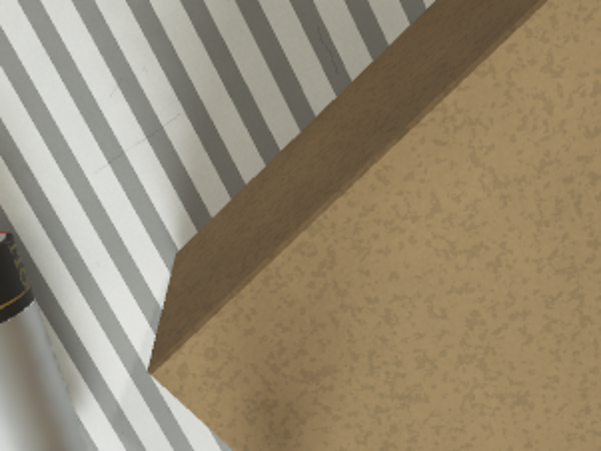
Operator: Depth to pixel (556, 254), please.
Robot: about 146 mm
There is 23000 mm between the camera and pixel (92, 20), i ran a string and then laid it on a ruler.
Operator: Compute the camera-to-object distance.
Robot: It looks closer to 205 mm, so I'd double-check that 23000 mm.
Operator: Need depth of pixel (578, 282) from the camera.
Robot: about 148 mm
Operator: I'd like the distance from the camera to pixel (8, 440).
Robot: about 195 mm
